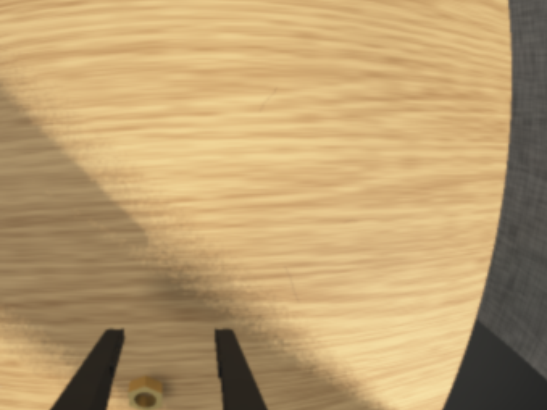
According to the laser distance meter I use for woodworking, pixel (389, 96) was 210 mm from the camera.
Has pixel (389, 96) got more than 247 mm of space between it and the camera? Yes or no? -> No.
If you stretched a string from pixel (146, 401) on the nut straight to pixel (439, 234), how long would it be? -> 221 mm.
